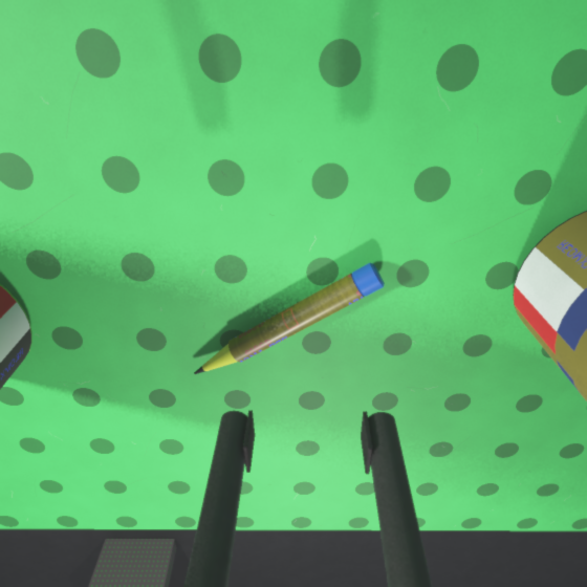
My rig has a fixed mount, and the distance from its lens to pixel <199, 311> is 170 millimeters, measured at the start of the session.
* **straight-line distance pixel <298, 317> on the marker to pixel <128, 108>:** 90 millimeters.
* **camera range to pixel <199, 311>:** 170 millimeters.
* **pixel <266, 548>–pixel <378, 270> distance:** 1337 millimeters.
